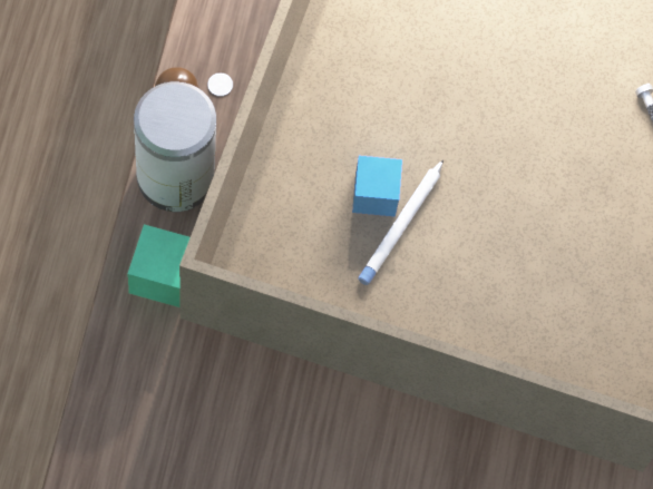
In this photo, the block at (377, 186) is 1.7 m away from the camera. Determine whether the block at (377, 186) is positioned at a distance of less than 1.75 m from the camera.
yep

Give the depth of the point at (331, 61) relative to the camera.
about 1.78 m

